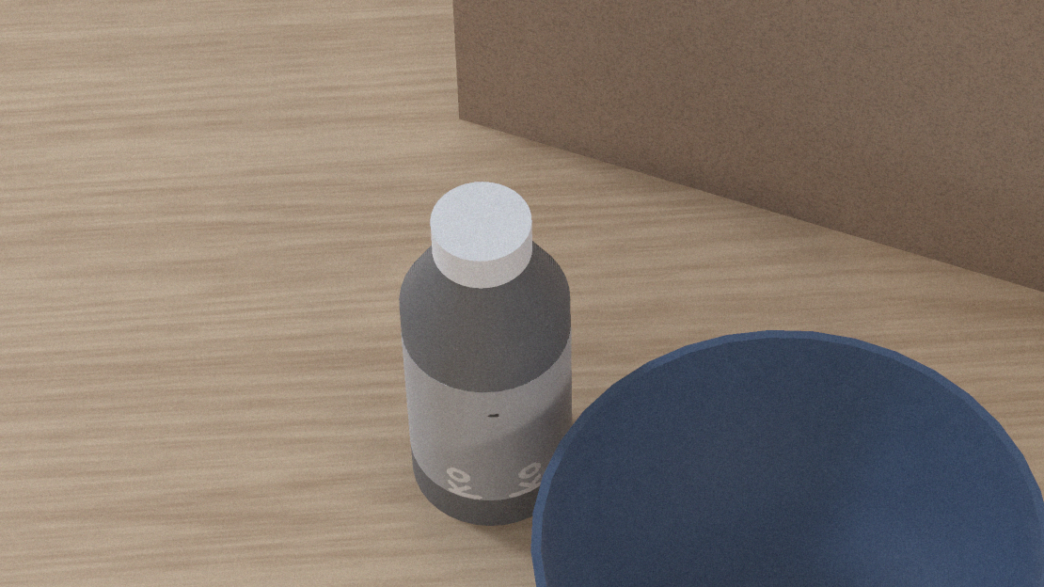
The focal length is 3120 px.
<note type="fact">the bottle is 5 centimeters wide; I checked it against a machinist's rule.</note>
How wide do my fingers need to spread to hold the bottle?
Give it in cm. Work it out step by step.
Real span = 5.0 cm (your figure)
There's nothing to calculate: the width is 5.0 cm.
